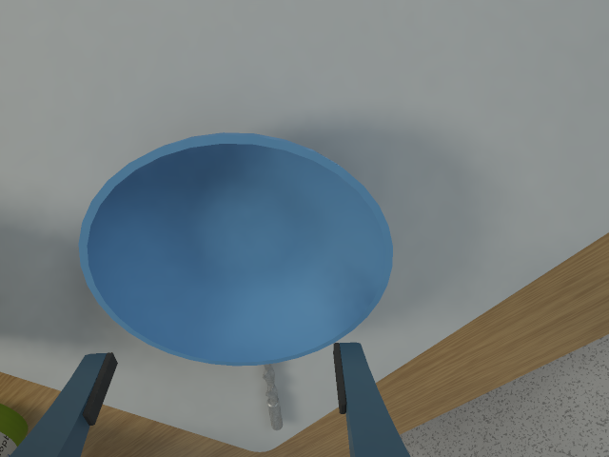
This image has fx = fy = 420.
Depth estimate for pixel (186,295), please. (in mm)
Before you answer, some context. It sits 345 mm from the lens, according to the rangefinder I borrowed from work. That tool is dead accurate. 345 mm
